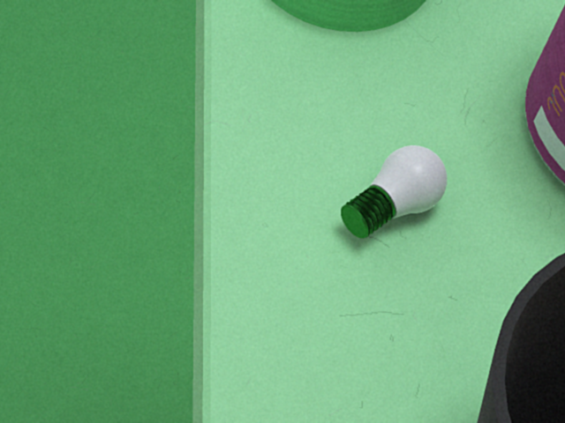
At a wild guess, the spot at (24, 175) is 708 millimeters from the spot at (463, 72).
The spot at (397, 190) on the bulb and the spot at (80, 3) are 1110 millimeters apart.
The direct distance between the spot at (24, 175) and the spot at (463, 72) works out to 968 millimeters.
